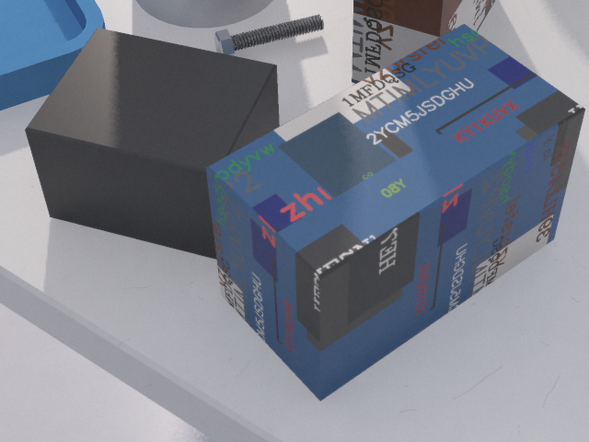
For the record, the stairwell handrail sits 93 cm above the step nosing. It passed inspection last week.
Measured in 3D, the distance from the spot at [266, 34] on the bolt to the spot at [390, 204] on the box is 19 cm.
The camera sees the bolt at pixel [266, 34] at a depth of 52 cm.
